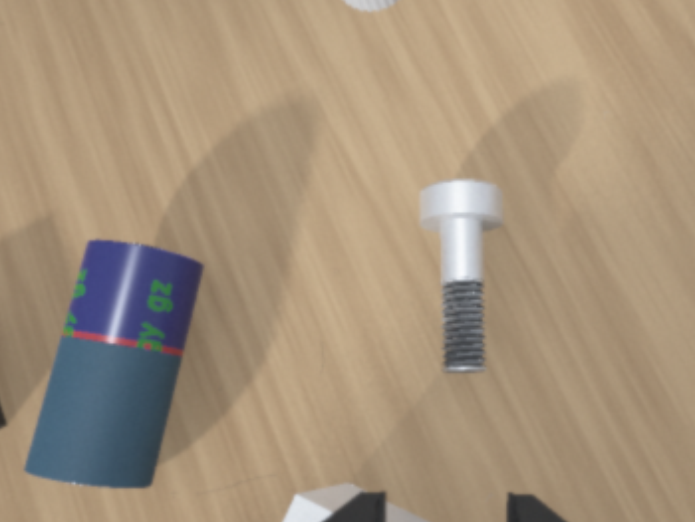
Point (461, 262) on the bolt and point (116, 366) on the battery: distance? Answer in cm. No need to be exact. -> Roughly 8 centimeters
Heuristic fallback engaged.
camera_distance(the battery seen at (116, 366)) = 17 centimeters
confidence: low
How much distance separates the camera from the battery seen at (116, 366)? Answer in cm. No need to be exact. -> Roughly 18 centimeters
